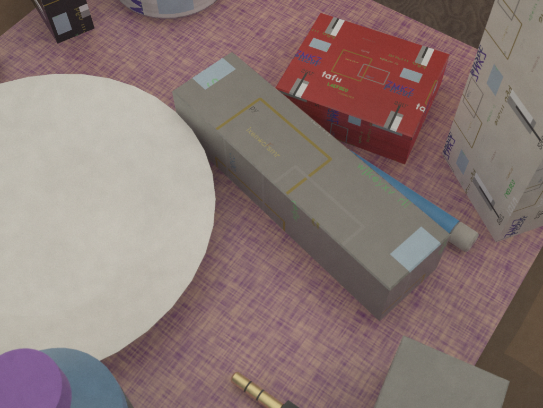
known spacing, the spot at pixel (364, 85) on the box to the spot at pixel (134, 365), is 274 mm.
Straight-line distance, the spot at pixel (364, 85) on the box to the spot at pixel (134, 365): 274 mm.
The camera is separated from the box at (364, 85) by 551 mm.
